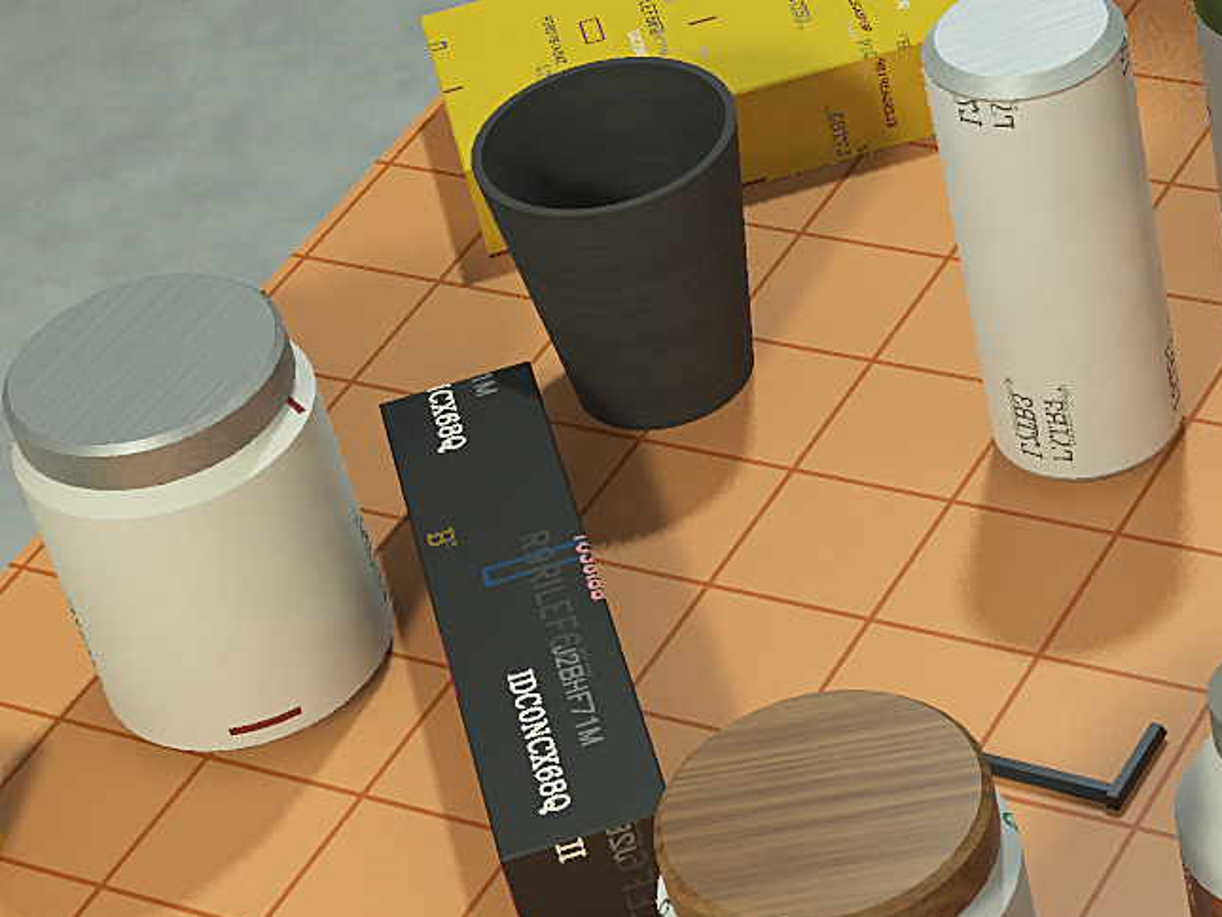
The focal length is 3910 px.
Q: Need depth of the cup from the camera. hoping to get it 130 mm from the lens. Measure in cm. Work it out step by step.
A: Physical size ~ 6.5 cm
Edges: (529, 291), (741, 193)
Size in pixels = sqrt((741 - 529)**2 + (291 - 193)**2) = 234 px
Depth = focal length * physical size / size in pixels = 3910 * 6.5 / 234 = 108.6 cm
